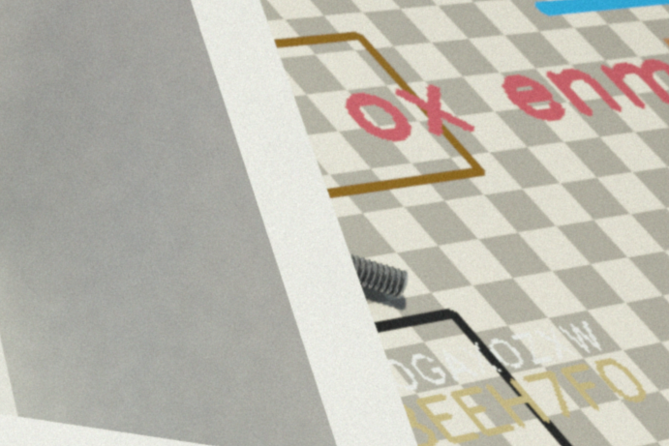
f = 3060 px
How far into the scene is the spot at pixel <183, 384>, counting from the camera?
approximately 15.6 in
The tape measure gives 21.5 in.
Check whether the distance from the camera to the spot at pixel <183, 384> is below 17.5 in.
no
